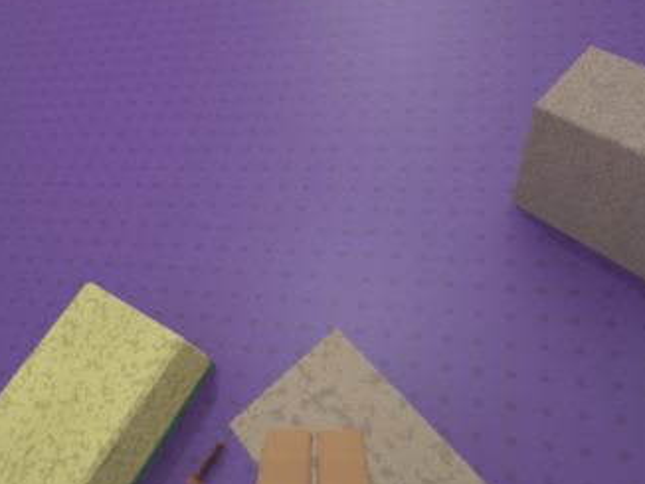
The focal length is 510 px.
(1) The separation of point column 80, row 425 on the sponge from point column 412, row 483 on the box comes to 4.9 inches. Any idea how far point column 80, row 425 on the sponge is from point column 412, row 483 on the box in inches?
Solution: 4.9 inches
